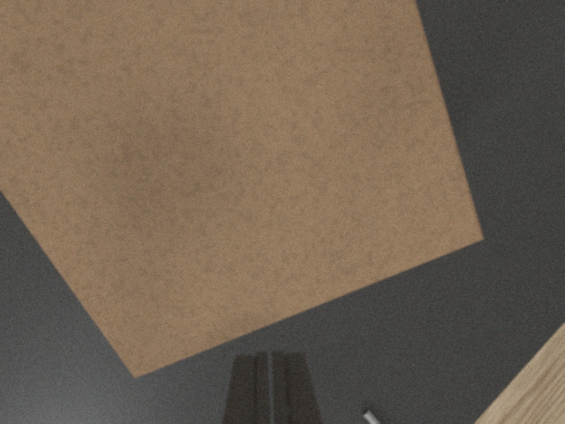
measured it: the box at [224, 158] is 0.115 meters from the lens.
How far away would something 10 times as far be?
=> 1.15 meters
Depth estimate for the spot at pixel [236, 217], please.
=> 0.121 meters
